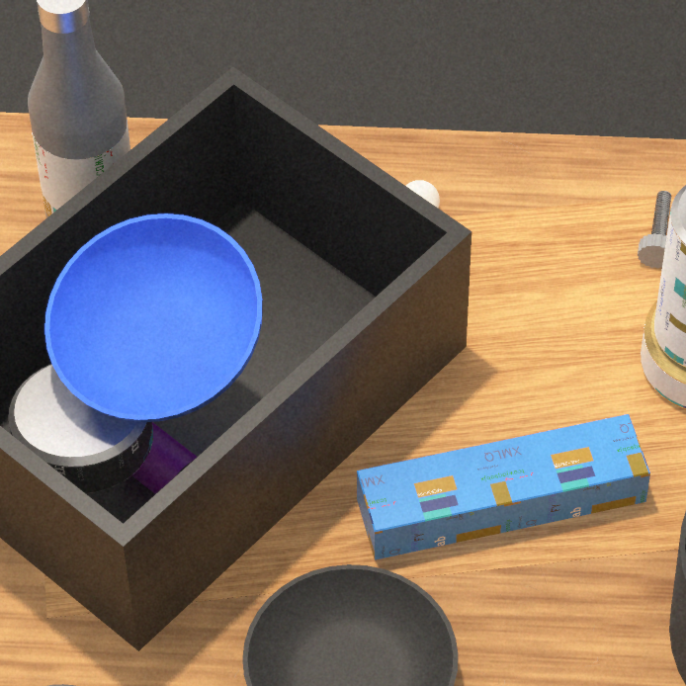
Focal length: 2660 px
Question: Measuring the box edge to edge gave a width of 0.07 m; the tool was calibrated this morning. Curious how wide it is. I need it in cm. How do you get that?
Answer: Physical size ~ 7.0 cm (your figure)
No estimate is needed, so the answer is 7.0 cm.
